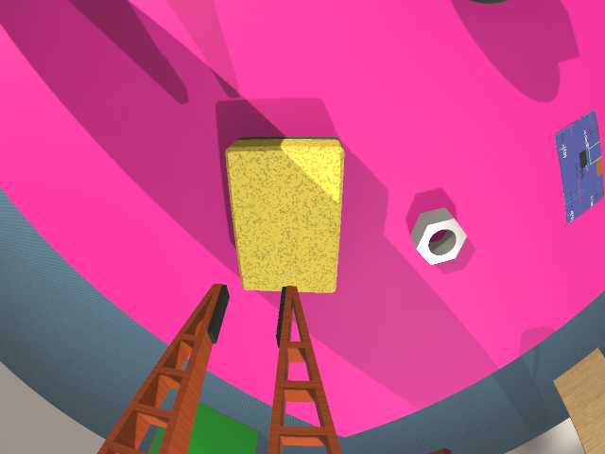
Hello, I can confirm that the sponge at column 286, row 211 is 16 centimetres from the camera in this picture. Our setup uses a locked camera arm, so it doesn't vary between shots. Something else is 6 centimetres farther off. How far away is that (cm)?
22

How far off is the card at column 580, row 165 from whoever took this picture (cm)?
16

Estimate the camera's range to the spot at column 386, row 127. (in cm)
16

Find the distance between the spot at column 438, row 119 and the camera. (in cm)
16

